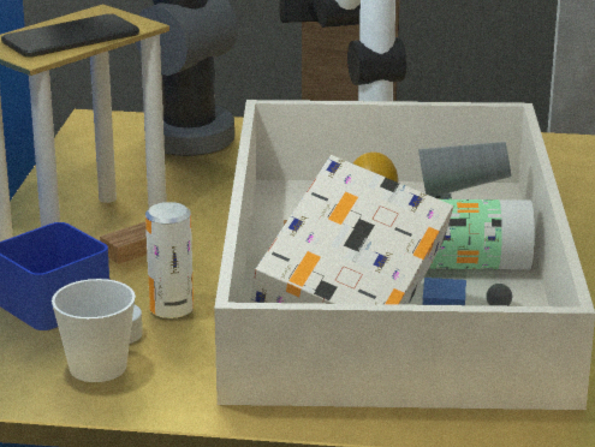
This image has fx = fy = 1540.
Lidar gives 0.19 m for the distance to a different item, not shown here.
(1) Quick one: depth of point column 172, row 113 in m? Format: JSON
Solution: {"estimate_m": 2.28}
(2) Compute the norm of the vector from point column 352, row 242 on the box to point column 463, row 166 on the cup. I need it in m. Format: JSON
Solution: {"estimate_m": 0.32}
